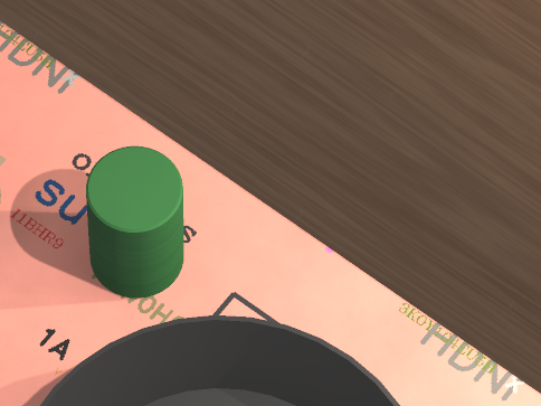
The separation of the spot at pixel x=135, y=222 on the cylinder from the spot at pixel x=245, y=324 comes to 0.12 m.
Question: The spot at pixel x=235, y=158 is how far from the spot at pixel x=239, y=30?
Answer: 0.28 m

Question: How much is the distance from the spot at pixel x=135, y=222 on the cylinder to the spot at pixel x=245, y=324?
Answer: 0.12 m

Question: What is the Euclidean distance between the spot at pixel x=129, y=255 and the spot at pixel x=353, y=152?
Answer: 0.92 m

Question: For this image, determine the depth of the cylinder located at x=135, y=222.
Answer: 3.24 m

